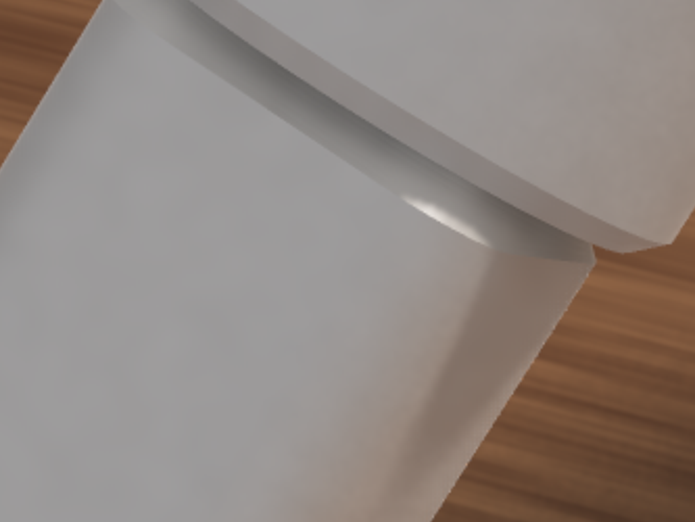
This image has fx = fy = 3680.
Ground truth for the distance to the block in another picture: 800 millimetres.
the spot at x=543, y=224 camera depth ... 366 millimetres
